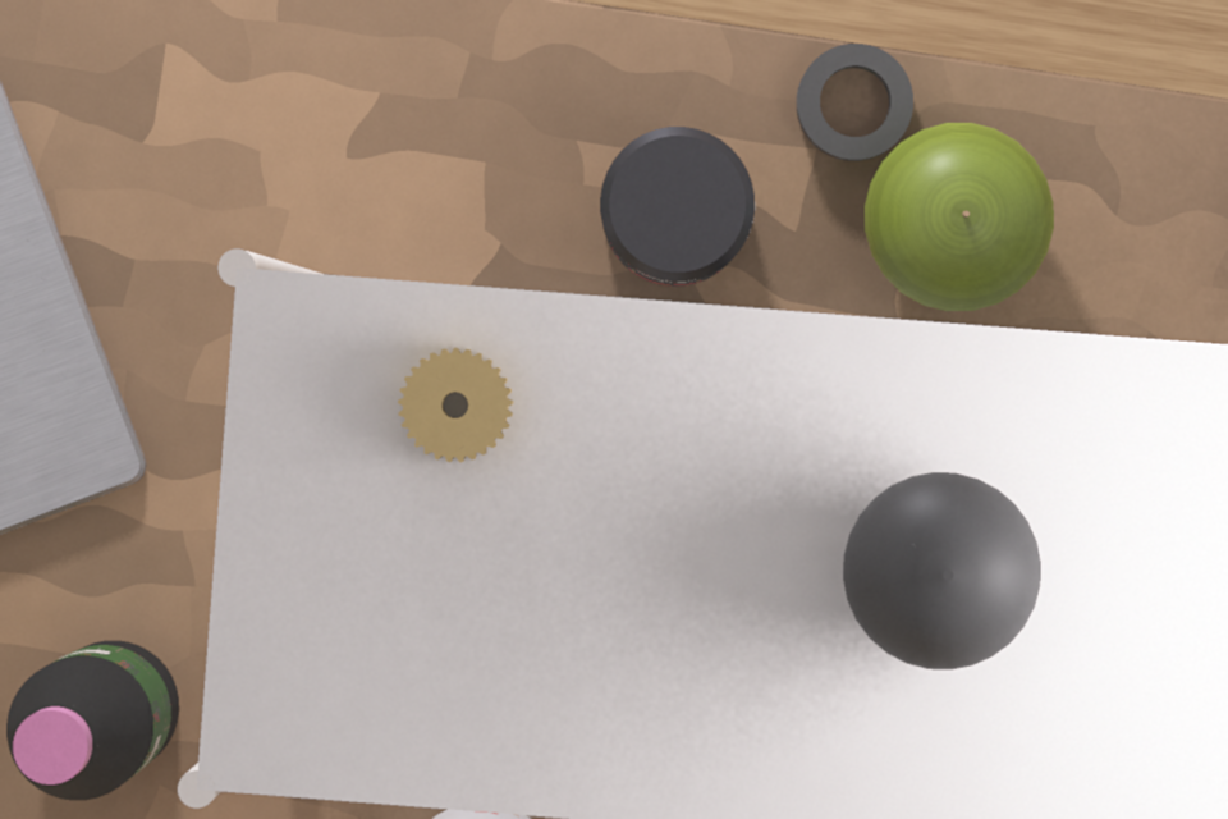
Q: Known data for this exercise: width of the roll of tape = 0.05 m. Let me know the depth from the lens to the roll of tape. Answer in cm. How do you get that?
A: Physical size ≈ 5.0 cm (given)
Edges: (796, 102), (912, 102)
Apparent size = 912 − 796 = 116 px
Focal length ≈ 4780 px
Depth = focal length × physical size / apparent size = 4780 × 5.0 / 116 = 206.0 cm
